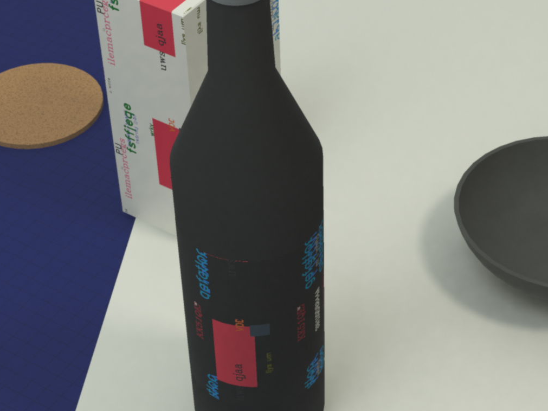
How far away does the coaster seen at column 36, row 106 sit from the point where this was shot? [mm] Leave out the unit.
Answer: 1032
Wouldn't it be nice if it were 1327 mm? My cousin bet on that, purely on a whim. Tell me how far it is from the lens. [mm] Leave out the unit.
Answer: 1032
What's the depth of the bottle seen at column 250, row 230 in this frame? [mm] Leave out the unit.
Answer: 676
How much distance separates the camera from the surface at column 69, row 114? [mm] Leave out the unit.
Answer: 1023
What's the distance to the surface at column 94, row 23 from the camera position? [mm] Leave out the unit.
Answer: 1117
